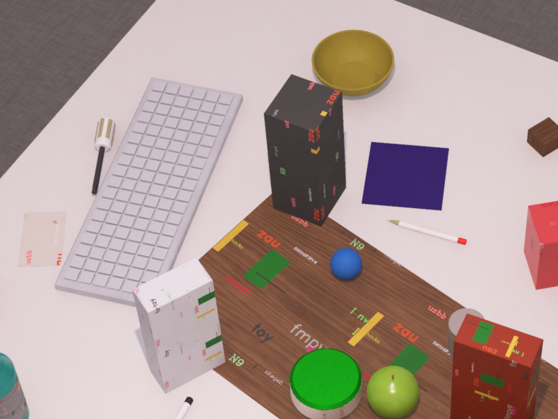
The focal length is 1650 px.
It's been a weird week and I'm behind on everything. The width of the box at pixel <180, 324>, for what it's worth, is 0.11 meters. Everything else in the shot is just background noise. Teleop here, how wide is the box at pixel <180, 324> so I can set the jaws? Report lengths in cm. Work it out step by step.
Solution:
Actual size ≈ 11.0 cm (from the question)
No estimate is needed, so the answer is 11.0 cm.
